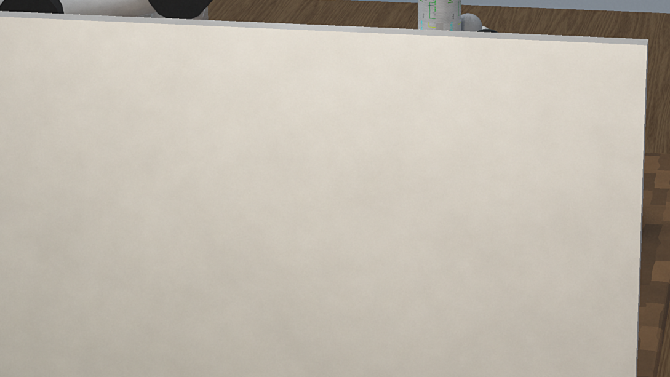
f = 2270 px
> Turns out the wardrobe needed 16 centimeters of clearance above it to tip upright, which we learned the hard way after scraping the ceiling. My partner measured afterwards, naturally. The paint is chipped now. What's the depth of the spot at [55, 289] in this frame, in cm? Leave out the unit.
242
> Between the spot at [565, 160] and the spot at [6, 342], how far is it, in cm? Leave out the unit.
65
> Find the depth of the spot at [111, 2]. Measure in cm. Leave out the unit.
339
